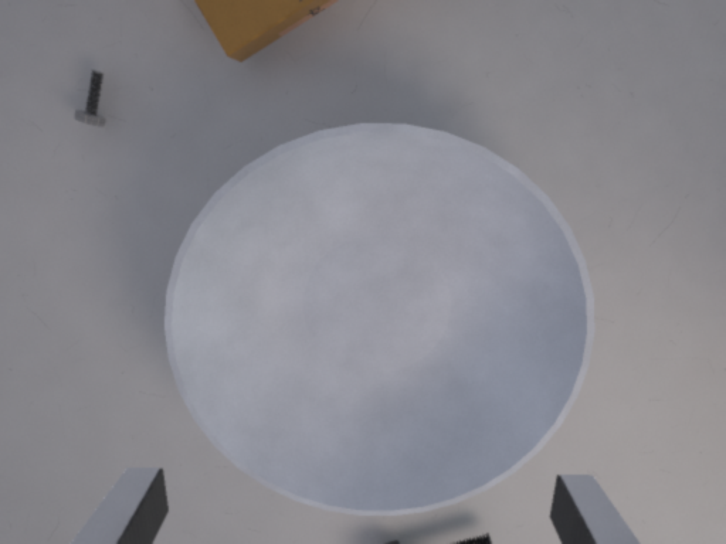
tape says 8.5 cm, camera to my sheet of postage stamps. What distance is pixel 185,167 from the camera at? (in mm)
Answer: 226 mm
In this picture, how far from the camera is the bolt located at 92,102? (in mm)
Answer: 211 mm
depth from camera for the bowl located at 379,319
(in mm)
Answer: 243 mm
